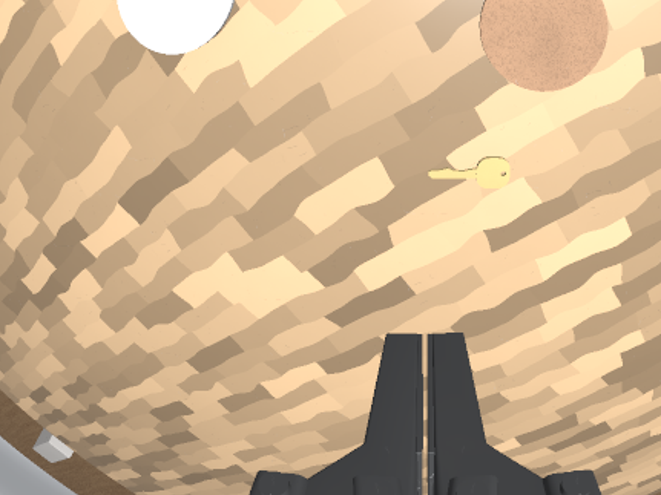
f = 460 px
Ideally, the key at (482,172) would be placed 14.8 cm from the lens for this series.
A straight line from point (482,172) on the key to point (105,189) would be 31.1 cm long.
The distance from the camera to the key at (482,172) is 30.6 cm.
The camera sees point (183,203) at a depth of 36.7 cm.
